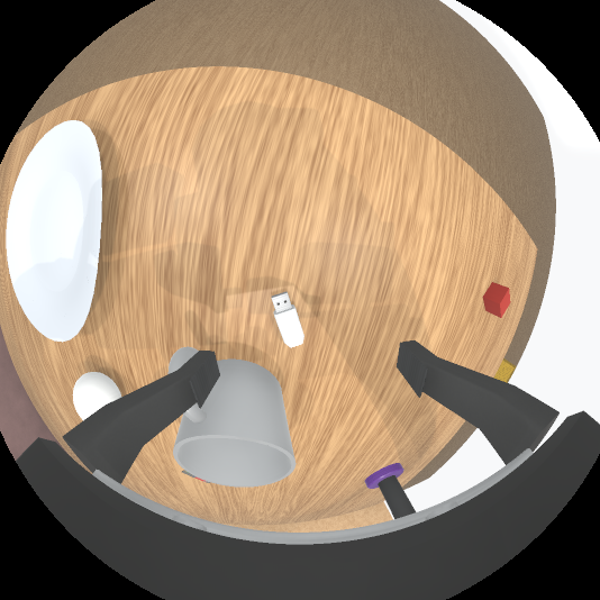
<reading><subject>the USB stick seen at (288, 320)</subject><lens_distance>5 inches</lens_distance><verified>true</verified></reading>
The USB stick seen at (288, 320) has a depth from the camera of 5 inches.
